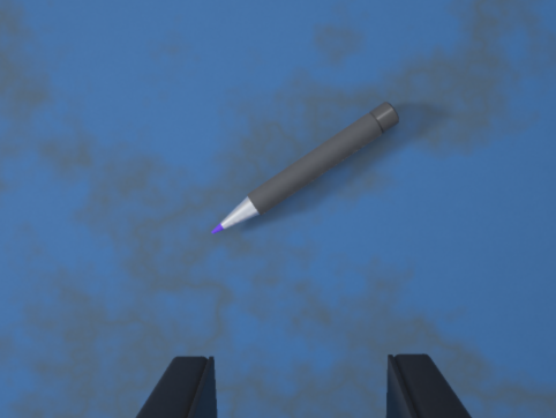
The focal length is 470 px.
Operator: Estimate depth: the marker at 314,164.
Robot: 23.1 centimeters
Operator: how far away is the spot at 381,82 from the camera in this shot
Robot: 24.1 centimeters
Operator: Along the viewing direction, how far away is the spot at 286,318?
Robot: 24.8 centimeters
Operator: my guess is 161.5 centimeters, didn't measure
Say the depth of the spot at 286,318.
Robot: 24.8 centimeters
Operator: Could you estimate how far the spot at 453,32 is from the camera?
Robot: 23.8 centimeters
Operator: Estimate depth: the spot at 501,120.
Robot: 23.9 centimeters
